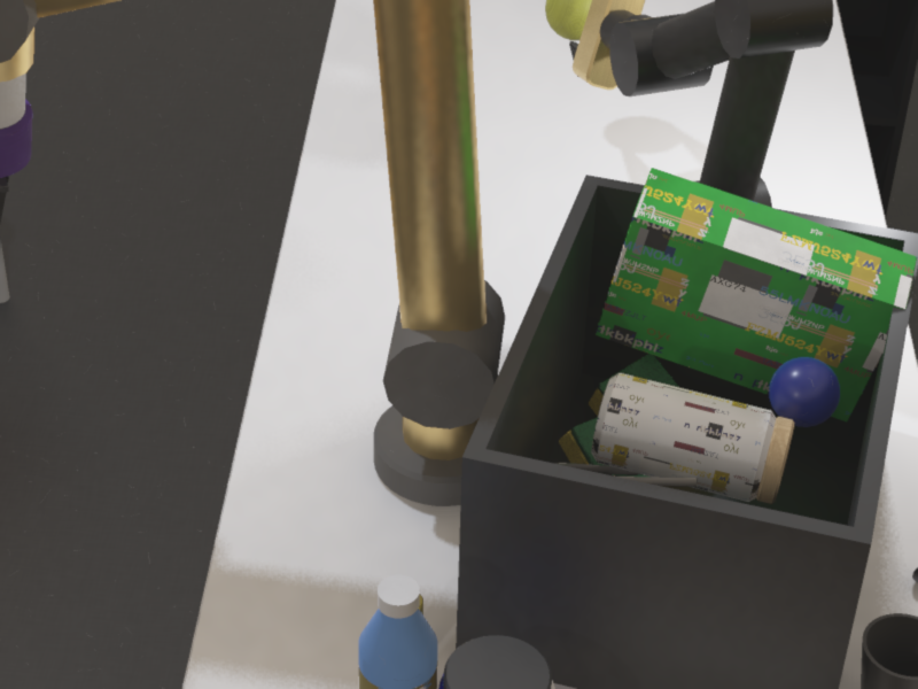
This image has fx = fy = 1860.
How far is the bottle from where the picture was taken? About 1.32 m
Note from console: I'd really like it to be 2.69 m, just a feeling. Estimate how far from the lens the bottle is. About 1.32 m
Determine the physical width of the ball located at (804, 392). About 0.06 m
